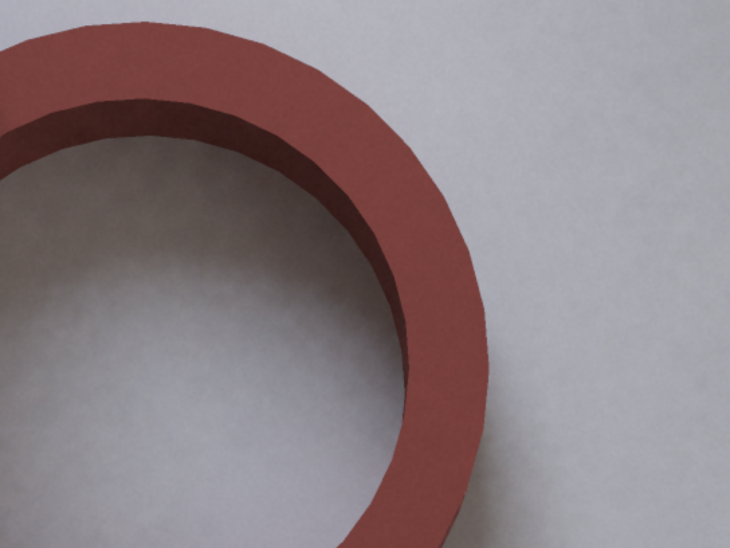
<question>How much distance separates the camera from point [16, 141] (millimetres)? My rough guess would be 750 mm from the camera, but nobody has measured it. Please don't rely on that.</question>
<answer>560 mm</answer>
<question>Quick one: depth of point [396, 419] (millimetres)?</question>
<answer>570 mm</answer>
